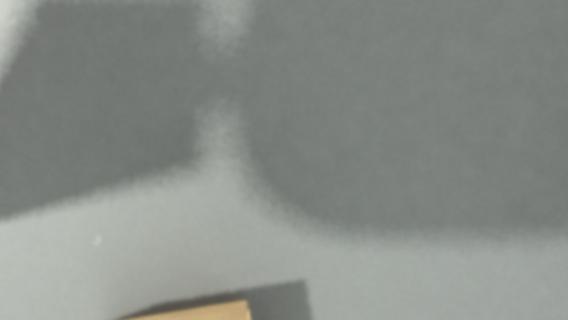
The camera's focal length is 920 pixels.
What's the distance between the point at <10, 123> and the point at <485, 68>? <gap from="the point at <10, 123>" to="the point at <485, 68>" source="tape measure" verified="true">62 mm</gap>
62 mm
